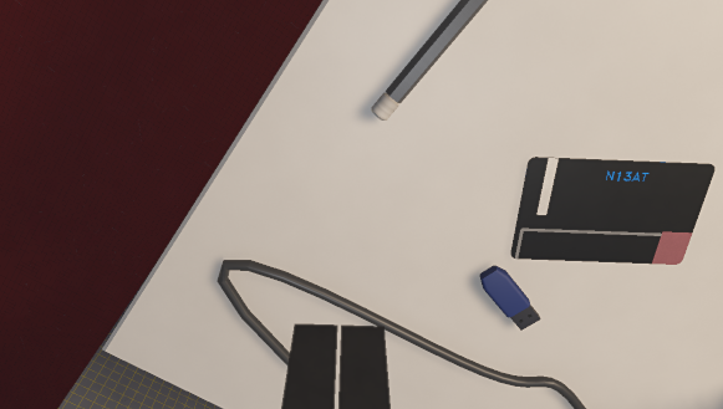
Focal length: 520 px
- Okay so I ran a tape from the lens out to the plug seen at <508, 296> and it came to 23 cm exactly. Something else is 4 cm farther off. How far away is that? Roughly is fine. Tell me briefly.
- That comes to 27 cm.
